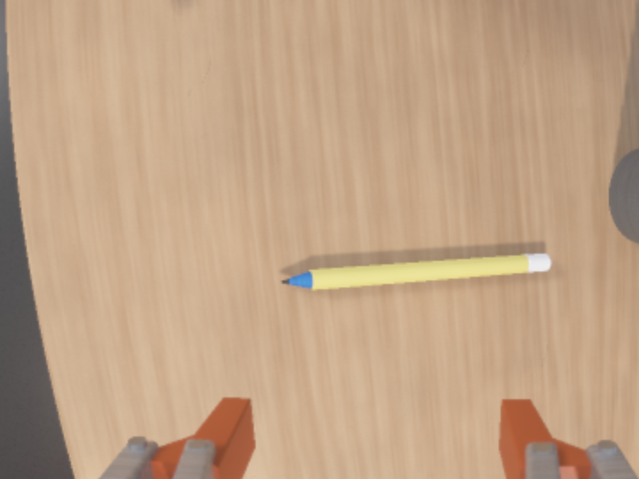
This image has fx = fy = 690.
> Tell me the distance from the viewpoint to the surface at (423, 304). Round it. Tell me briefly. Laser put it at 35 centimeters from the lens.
The range from the camera to the surface at (423, 304) is 35 centimeters.
